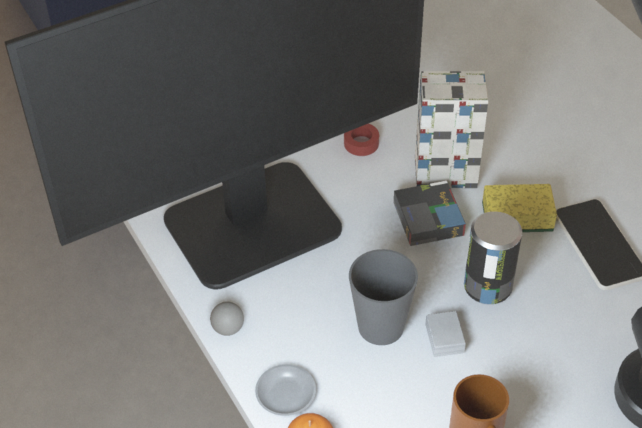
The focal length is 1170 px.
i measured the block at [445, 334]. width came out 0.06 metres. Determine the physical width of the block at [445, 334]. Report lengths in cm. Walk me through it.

True size: about 6.0 cm, as given
No estimate is needed, so the answer is 6.0 cm.
